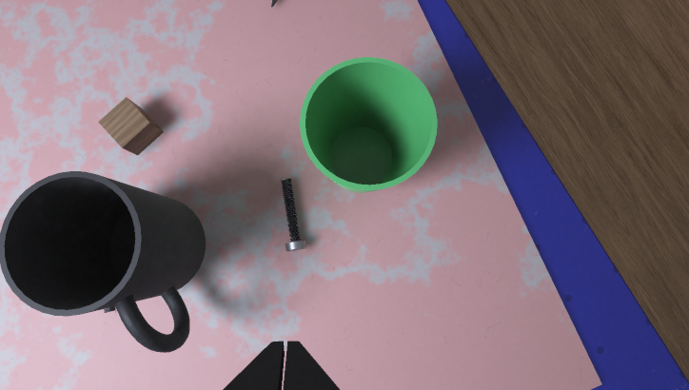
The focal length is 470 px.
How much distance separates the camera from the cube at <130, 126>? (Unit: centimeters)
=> 32.9
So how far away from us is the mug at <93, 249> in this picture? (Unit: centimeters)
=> 31.7
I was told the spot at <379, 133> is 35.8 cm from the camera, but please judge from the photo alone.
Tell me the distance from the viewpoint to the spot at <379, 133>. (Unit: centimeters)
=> 35.2
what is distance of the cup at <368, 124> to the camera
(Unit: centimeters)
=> 34.5
